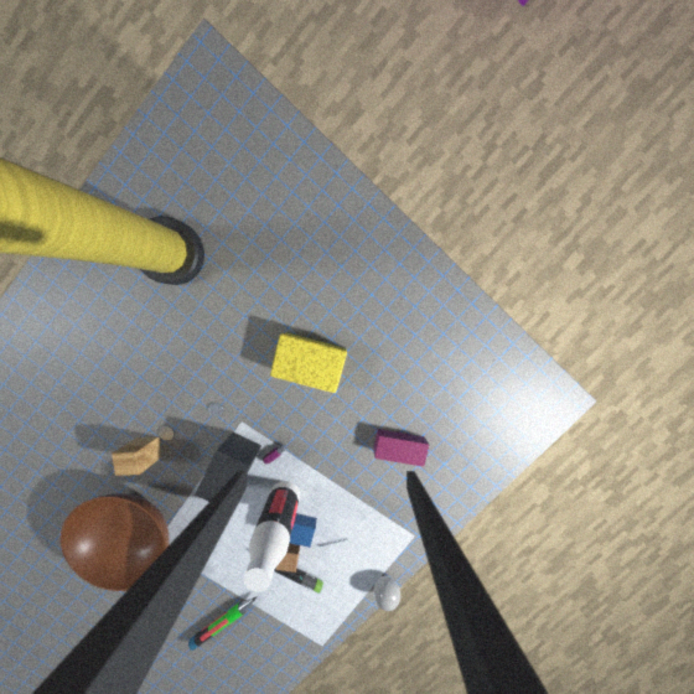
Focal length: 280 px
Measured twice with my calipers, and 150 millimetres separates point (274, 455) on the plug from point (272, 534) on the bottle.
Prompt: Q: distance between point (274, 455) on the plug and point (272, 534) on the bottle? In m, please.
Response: 0.15 meters

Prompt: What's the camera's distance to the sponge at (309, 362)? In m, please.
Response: 0.533 meters

